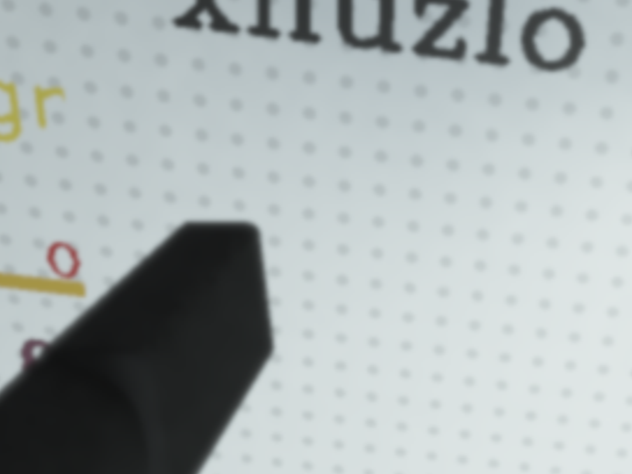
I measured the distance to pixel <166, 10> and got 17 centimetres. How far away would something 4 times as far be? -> 68 centimetres
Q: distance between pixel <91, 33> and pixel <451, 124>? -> ~7.4 centimetres
